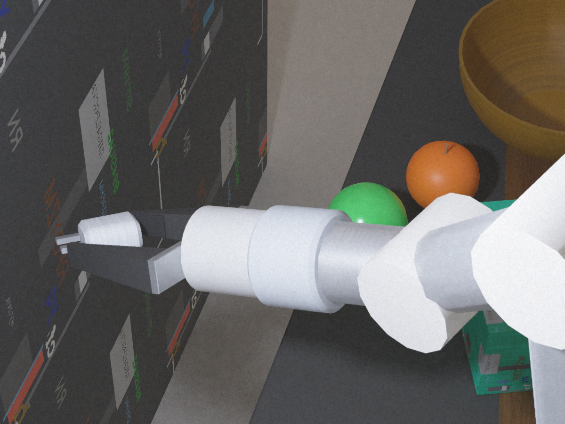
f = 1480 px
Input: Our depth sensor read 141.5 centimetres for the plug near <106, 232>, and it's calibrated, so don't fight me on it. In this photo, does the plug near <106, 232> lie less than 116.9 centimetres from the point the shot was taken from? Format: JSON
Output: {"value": false}
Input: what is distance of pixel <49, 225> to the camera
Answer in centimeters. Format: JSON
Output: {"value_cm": 183.6}
